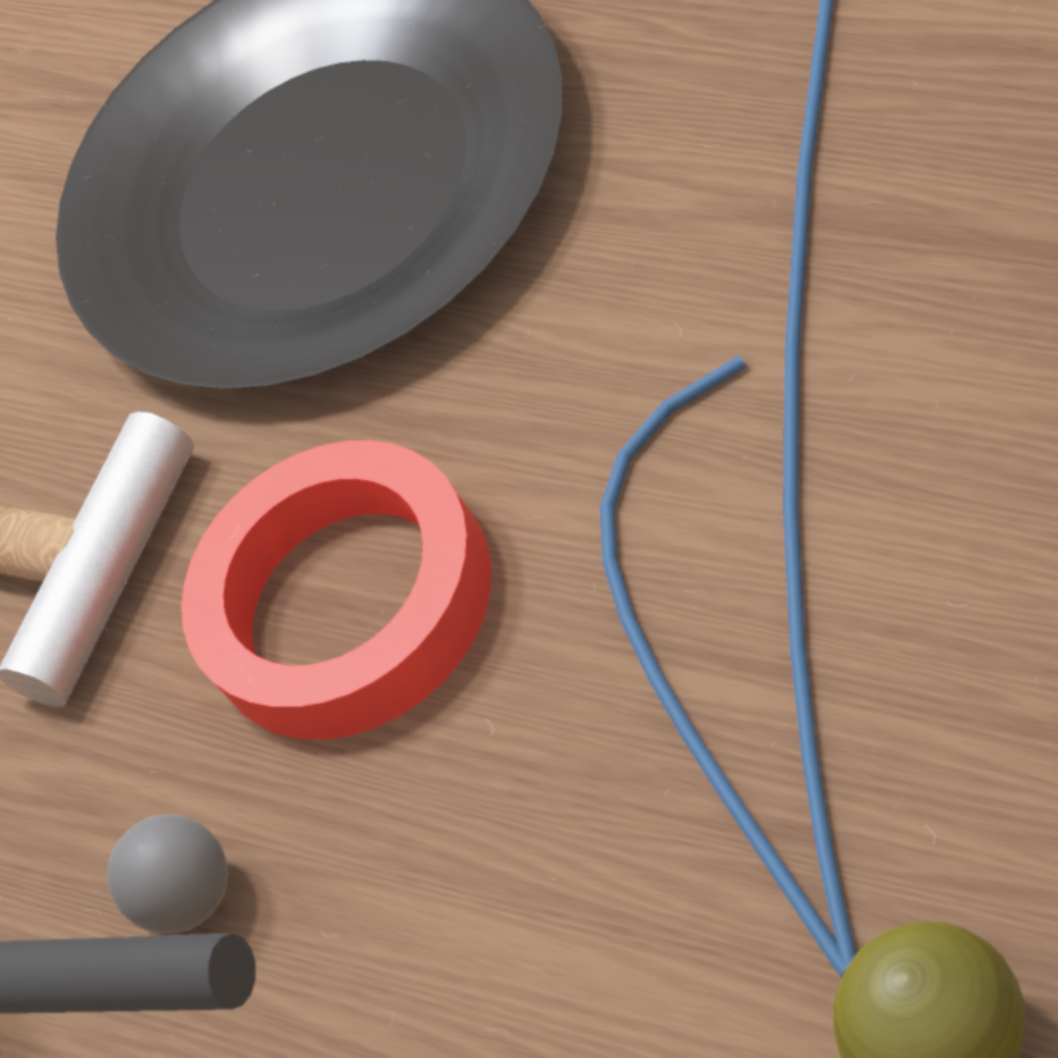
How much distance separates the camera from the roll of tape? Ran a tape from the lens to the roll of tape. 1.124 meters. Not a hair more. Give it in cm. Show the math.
Depth ~ 112.4 cm (your figure)
No estimate is needed, so the answer is 112.4 cm.
